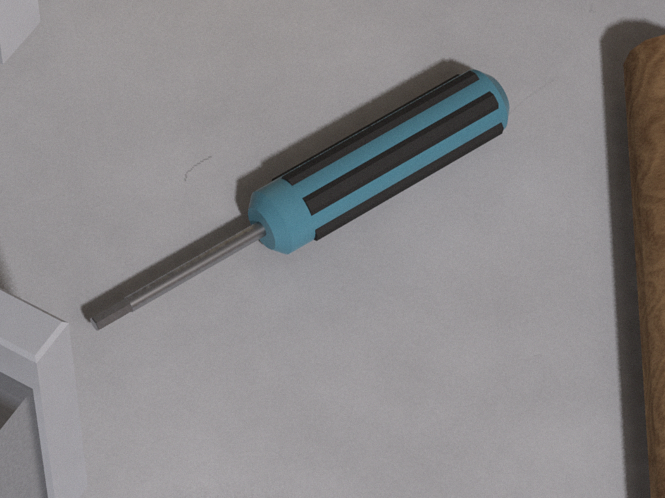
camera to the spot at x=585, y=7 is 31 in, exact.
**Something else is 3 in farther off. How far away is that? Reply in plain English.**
That comes to 34 in.

